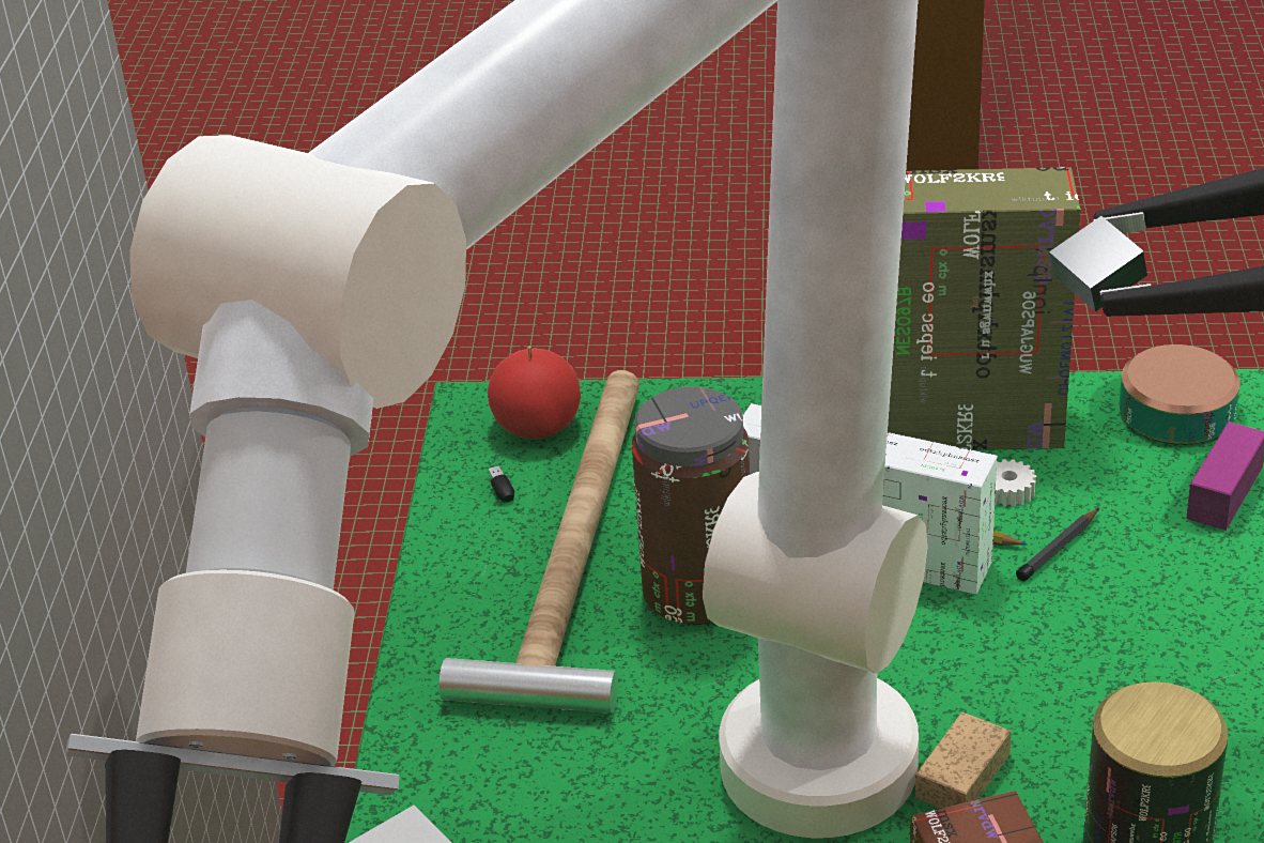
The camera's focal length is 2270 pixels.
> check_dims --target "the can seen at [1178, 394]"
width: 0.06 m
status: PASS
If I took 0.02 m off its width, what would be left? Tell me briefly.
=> Going by the figure you gave, it's 0.04 m.
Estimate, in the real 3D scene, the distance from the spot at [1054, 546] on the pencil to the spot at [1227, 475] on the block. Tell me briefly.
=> 0.09 m
